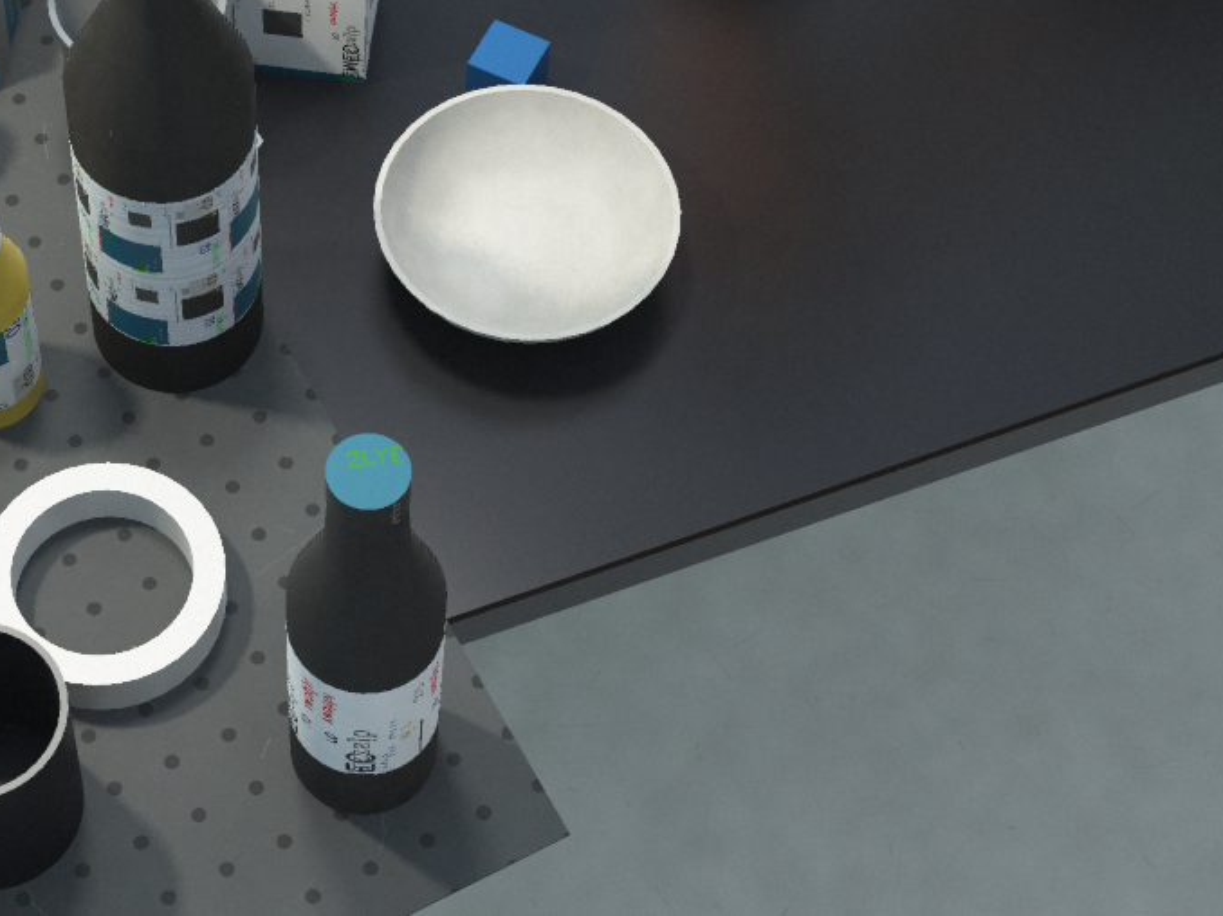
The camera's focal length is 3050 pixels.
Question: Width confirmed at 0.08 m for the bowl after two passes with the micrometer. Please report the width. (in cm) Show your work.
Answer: Physical size = 8.0 cm (from the question)
Answer: 8.0 cm
